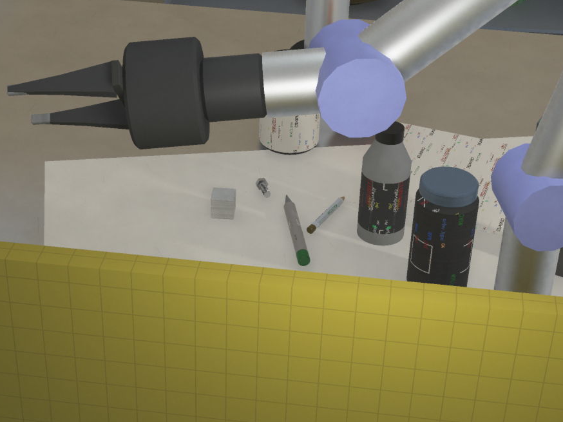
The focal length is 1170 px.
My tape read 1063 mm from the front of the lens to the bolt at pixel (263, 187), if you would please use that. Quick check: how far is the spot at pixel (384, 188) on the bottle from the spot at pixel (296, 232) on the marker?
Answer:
Around 85 mm
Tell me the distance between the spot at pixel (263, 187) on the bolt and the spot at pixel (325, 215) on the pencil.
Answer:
Around 70 mm
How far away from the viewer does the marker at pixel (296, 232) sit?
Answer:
Around 996 mm
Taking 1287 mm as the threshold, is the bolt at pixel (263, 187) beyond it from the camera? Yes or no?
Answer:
No
